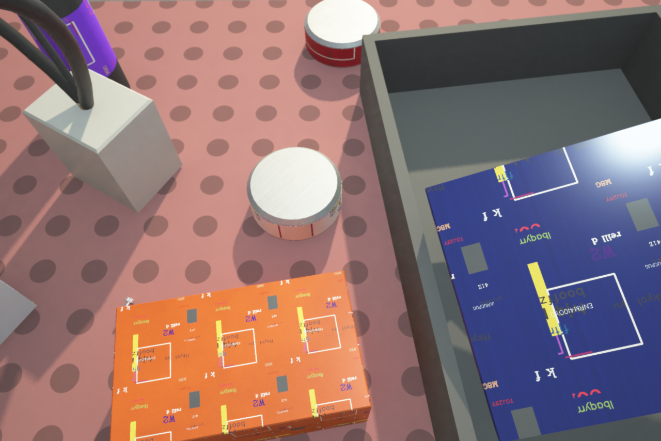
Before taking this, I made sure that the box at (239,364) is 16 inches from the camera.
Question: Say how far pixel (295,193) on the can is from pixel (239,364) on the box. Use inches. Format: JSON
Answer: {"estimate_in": 7.7}

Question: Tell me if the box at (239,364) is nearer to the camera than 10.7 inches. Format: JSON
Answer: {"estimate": false}

